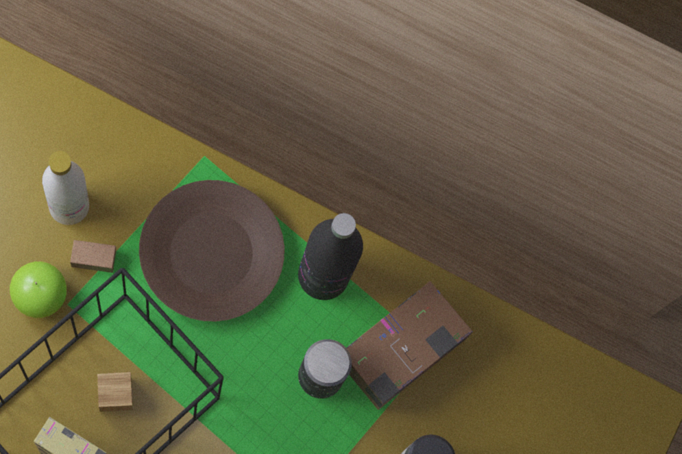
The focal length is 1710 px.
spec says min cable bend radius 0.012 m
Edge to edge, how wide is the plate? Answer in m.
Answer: Maybe 0.21 m.
